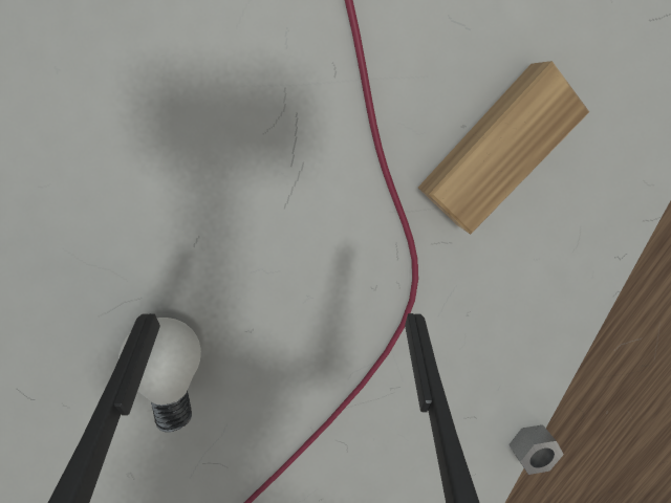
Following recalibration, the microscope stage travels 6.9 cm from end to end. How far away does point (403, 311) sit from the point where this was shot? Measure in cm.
21.4
